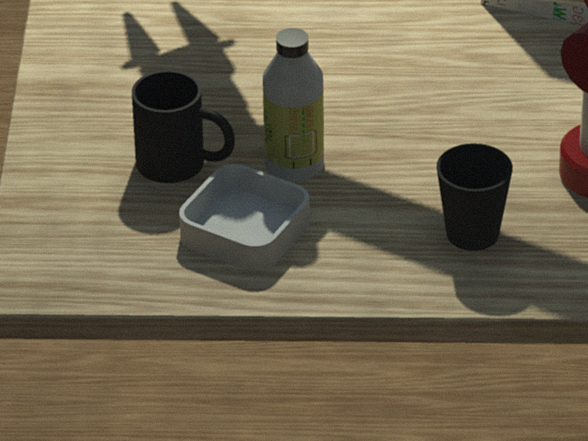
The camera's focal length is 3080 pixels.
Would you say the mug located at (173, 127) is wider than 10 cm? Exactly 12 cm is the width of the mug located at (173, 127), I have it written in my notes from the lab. Yes
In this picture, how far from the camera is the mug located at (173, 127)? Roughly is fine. Roughly 383 cm
